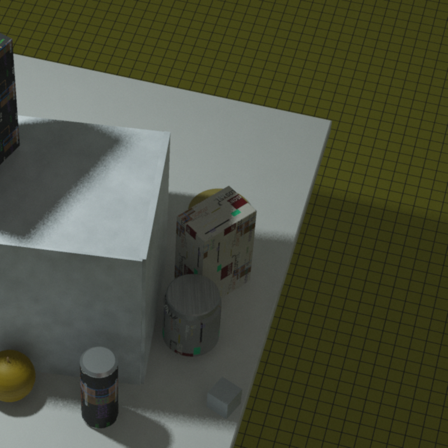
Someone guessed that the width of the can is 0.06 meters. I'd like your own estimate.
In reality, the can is 0.05 meters wide.
